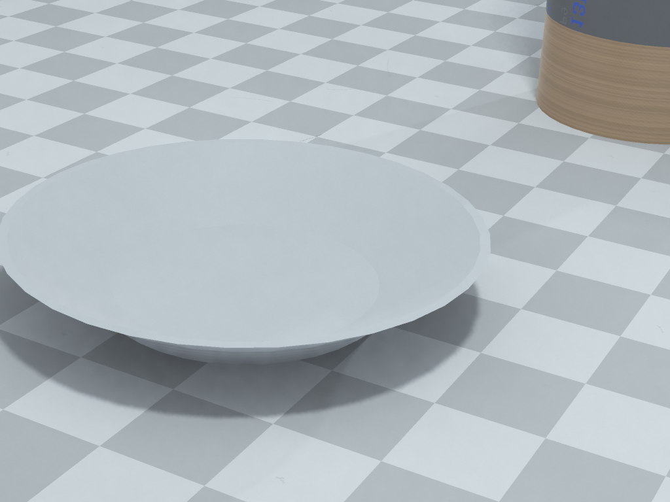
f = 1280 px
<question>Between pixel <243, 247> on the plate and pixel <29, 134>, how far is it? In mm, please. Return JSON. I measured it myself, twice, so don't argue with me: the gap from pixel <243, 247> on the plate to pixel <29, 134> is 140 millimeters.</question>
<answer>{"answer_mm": 140}</answer>
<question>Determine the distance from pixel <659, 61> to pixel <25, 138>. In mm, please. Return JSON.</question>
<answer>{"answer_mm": 253}</answer>
